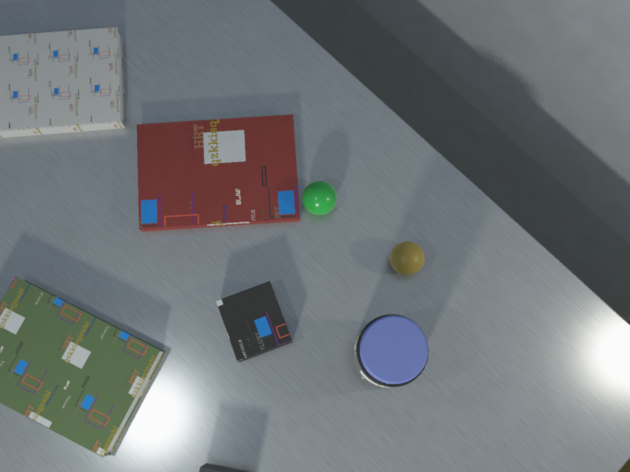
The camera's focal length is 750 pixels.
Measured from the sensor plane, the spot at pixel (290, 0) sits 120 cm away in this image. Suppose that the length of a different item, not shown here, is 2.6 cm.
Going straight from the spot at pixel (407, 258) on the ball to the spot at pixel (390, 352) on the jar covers 11 cm.
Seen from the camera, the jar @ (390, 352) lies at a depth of 65 cm.
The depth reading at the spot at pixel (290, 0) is 120 cm.
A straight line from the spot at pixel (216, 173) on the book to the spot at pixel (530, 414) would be 39 cm long.
